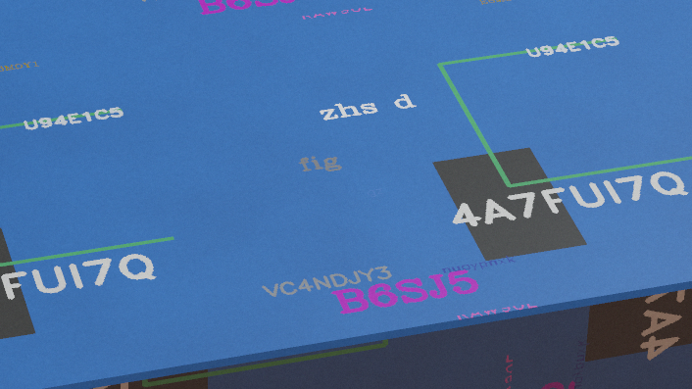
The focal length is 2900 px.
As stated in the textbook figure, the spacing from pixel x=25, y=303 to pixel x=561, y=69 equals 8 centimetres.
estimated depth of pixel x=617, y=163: 35 centimetres
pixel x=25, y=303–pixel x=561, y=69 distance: 8 centimetres
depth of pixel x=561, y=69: 37 centimetres
